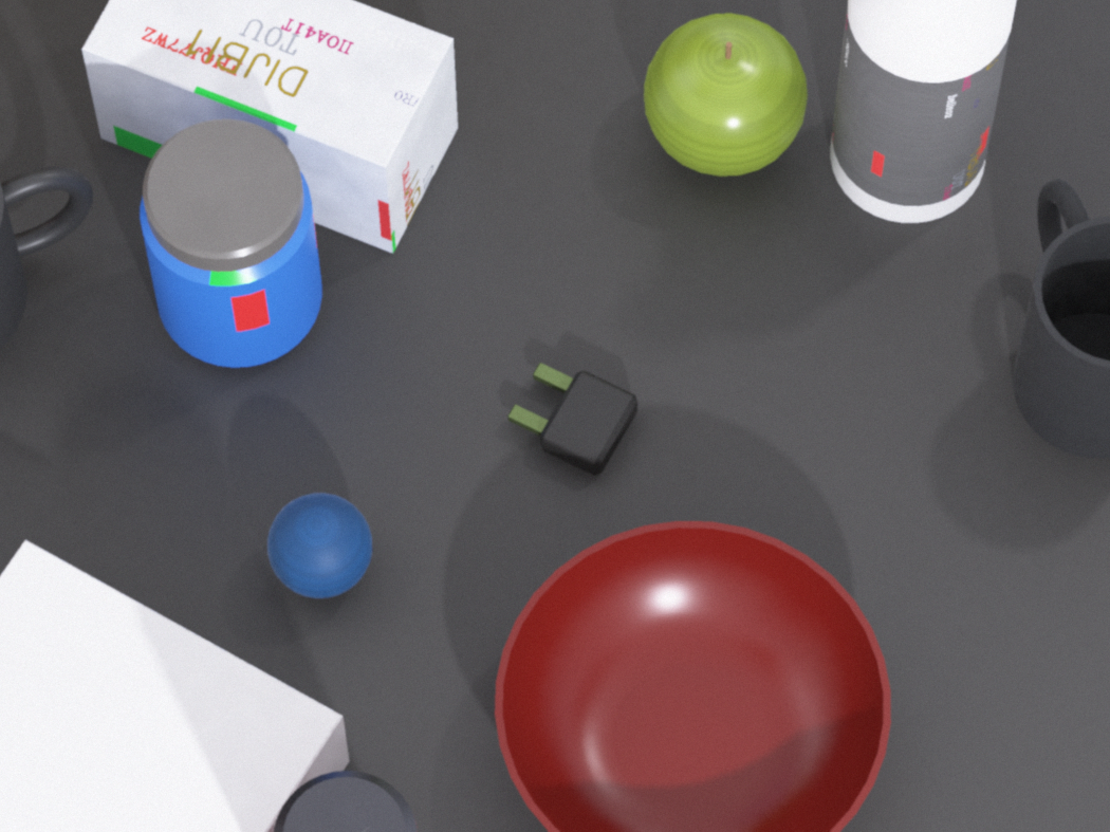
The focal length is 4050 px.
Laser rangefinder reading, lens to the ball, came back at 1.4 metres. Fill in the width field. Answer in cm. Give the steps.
Depth: about 140.0 cm (from the question)
Edges: (267, 545), (371, 545)
Span in pixels = 371 - 267 = 104 px
Real span = depth * span in pixels / focal length = 140.0 * 104 / 4050 = 3.6 cm
